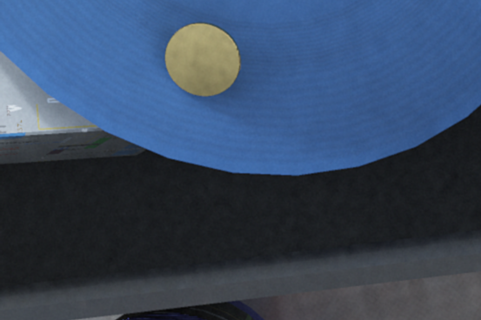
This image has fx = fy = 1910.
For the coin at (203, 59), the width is 2.4 cm.
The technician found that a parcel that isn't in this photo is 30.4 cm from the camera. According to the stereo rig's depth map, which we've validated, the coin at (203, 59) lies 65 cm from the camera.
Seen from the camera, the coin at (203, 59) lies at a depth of 65 cm.
